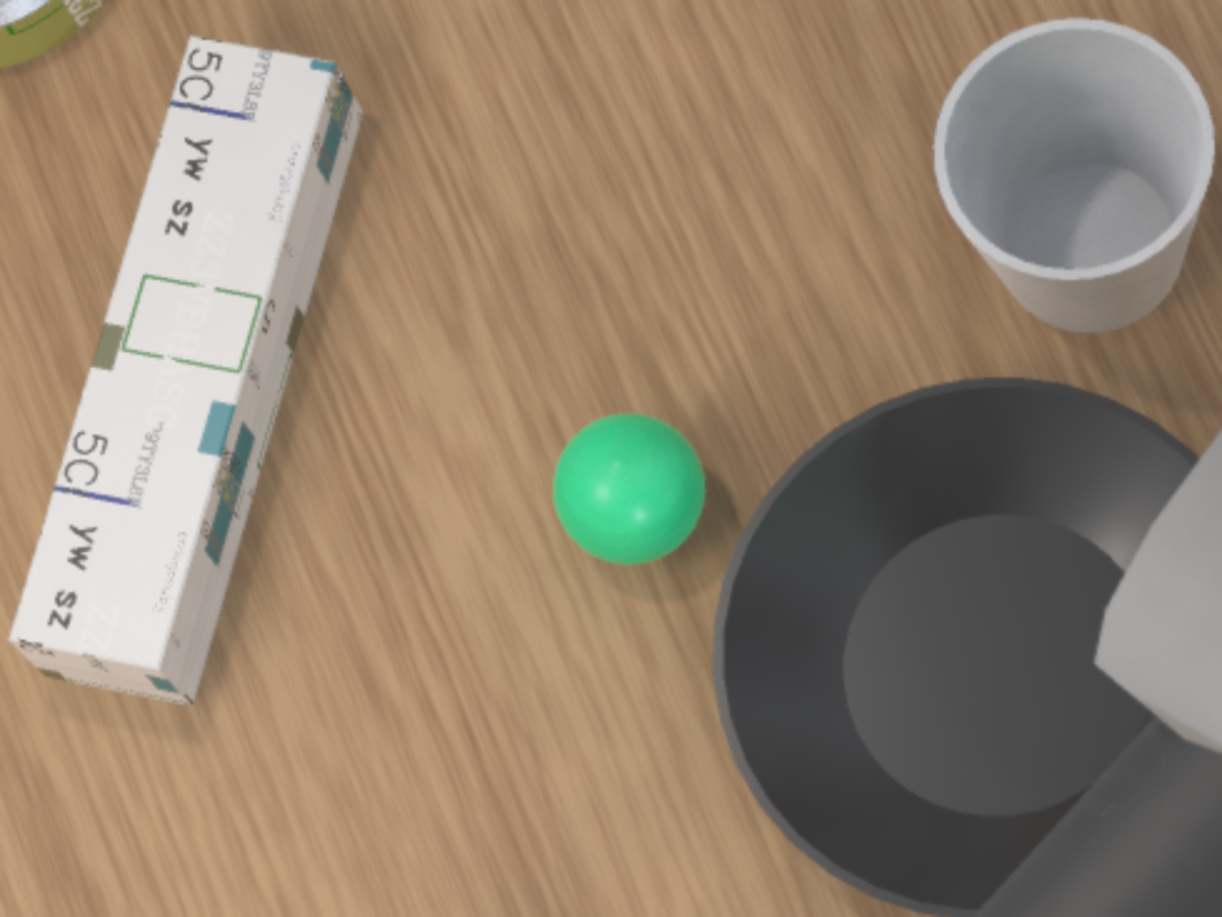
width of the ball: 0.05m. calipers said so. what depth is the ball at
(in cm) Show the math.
Actual span = 5.0 cm (given)
Endpoints: (553, 488), (703, 488)
Span in pixels = 703 - 553 = 150 px
Focal length ~ 4740 px
Depth = focal length * actual span / span in pixels = 4740 * 5.0 / 150 = 158.0 cm
